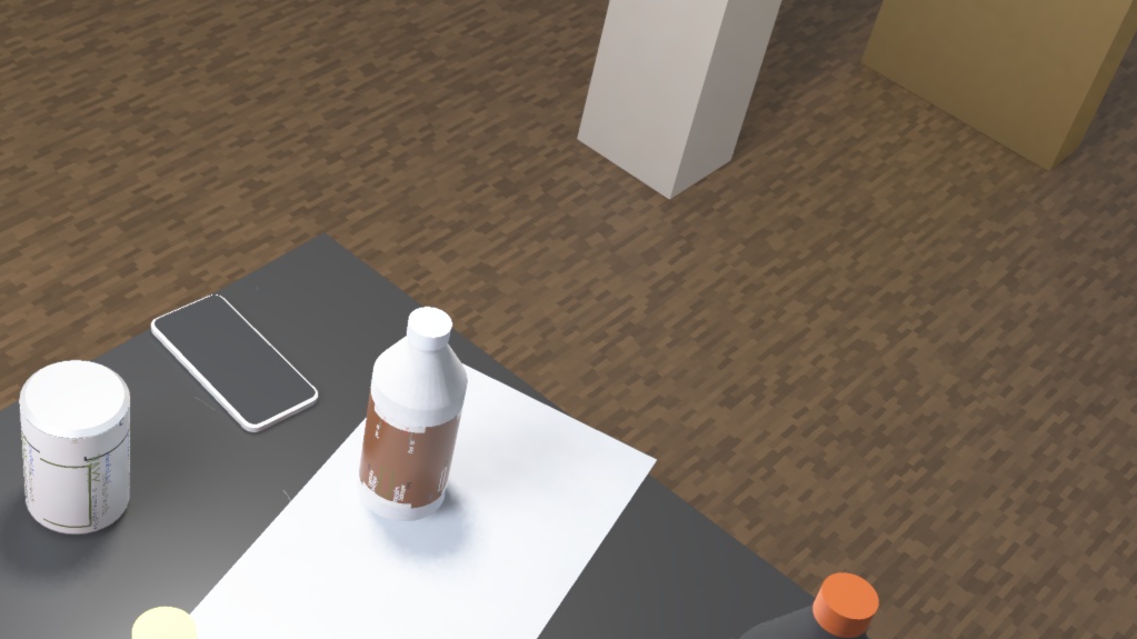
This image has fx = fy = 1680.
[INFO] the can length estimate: 12.6 centimeters
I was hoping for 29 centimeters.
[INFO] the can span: 12.6 centimeters
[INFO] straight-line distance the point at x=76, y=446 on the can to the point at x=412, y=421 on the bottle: 23.2 centimeters
